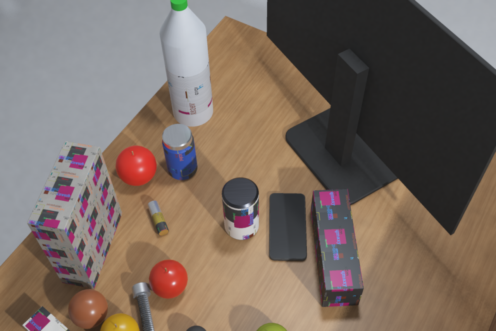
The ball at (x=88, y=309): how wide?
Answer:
Around 6.6 cm.
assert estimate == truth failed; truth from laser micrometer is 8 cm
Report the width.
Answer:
8 cm.
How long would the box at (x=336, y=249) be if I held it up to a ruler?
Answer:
Around 25.8 cm.
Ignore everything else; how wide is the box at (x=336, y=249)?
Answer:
Around 9.1 cm.
